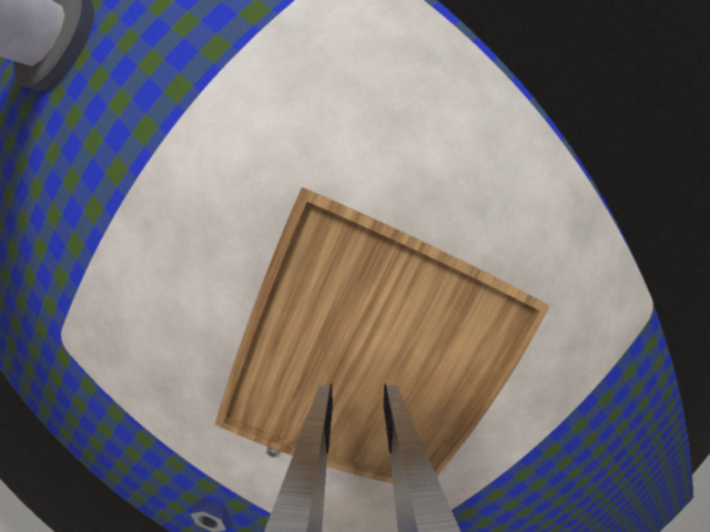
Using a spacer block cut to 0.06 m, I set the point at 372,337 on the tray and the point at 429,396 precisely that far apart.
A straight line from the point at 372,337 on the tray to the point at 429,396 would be 0.06 m long.
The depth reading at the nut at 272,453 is 0.213 m.
